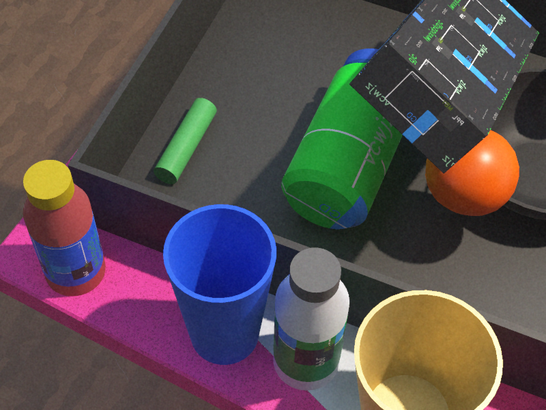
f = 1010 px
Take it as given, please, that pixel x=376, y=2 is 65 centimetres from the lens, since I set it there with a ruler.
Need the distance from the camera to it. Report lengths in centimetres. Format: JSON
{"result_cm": 65}
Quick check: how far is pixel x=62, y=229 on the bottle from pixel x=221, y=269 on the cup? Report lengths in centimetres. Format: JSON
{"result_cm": 8.1}
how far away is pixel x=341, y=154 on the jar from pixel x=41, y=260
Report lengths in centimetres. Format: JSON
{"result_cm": 16.3}
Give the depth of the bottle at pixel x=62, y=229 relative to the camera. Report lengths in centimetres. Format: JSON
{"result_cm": 48.4}
